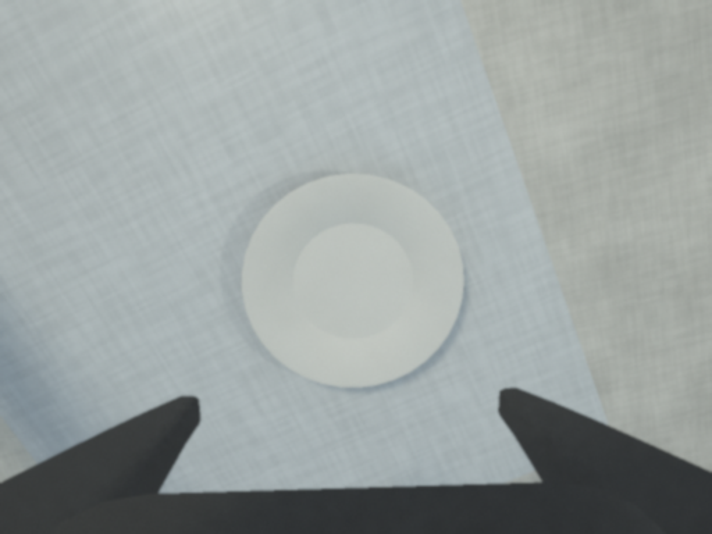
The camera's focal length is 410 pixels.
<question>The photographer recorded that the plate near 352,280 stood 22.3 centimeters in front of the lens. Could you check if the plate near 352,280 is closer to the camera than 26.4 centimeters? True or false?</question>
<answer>True.</answer>
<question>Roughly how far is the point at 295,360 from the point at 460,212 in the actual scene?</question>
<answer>12.1 centimeters.</answer>
